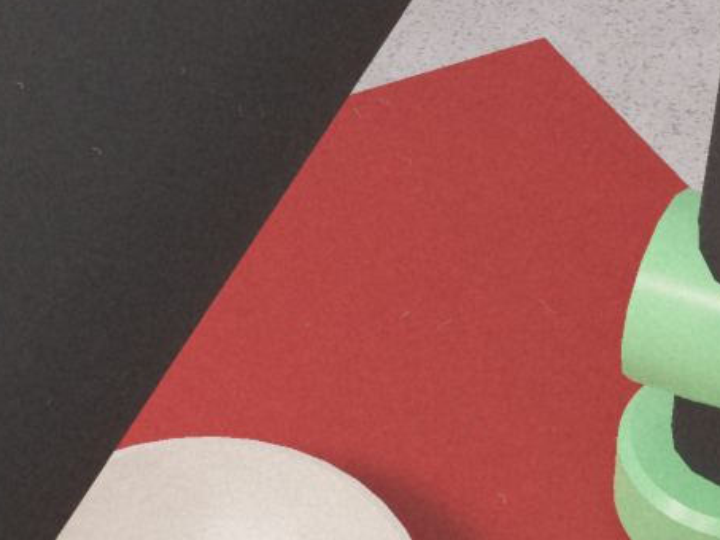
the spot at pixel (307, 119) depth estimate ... 163mm
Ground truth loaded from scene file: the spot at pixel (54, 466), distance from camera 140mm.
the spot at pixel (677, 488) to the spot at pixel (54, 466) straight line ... 435mm
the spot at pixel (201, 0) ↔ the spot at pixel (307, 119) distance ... 20mm
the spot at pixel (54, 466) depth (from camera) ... 140mm
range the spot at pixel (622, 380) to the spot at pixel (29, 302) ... 521mm
